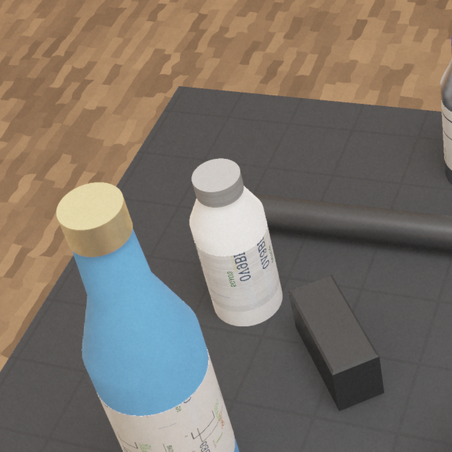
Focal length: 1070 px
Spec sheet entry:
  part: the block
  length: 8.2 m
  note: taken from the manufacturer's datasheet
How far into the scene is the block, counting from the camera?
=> 64.2 cm.
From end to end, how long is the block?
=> 8.2 m can't be right. It looks like about 8.2 cm.
